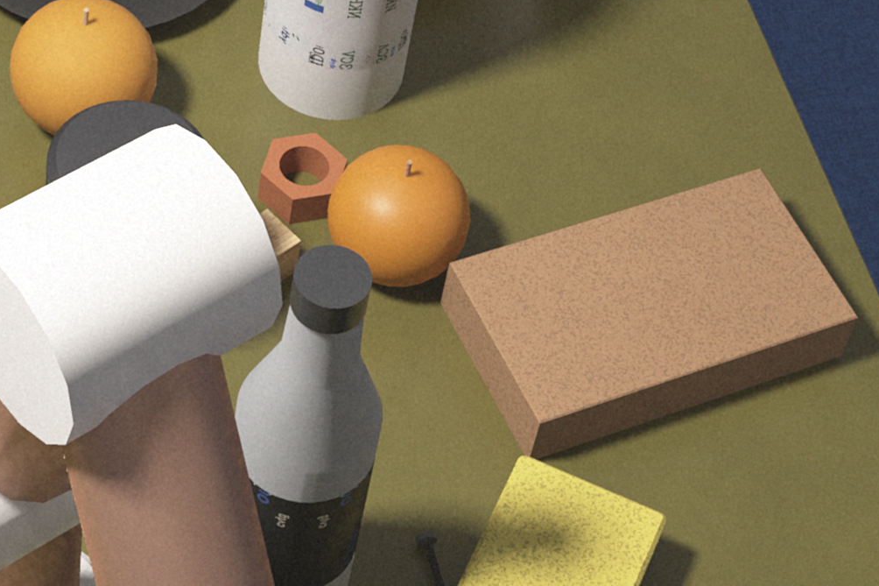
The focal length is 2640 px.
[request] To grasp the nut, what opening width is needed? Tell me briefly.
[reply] Something like 3.6 cm.
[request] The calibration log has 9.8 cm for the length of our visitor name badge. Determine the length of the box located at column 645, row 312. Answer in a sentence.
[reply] I'd put the box located at column 645, row 312 at 17.9 cm.
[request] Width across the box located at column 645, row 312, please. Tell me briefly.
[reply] Somewhere near 10.3 cm.
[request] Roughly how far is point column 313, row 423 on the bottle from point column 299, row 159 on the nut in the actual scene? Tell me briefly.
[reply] About 29.7 cm apart.
